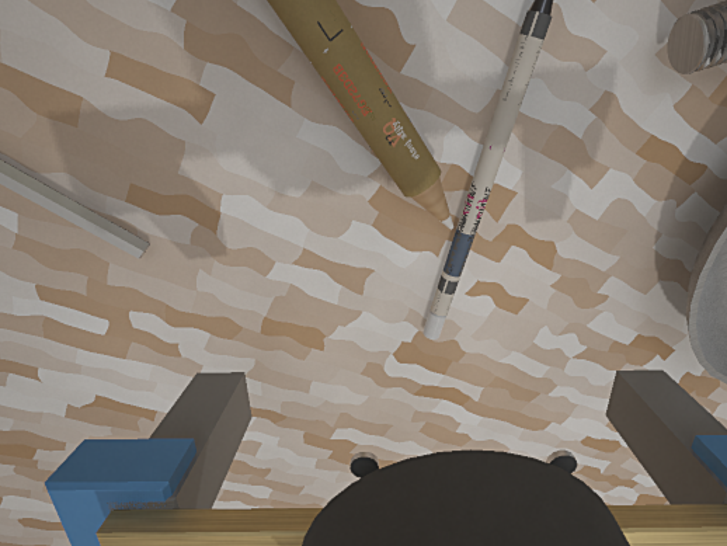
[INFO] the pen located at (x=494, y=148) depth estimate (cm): 14.4
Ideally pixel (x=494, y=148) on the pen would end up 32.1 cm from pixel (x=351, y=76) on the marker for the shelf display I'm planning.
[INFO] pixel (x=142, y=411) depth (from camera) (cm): 20.3
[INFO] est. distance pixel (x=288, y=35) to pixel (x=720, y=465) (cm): 15.4
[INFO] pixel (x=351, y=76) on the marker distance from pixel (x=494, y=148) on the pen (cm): 5.4
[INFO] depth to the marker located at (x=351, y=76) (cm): 12.4
